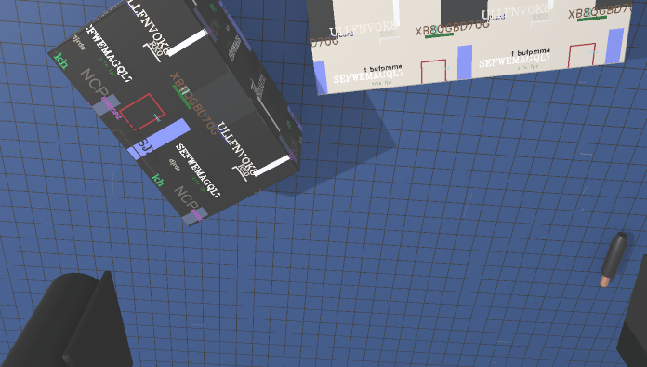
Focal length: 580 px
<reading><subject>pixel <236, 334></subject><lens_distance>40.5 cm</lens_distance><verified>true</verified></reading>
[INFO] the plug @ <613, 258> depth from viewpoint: 36.5 cm.
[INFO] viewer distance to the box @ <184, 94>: 25.9 cm.
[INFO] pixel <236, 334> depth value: 40.5 cm.
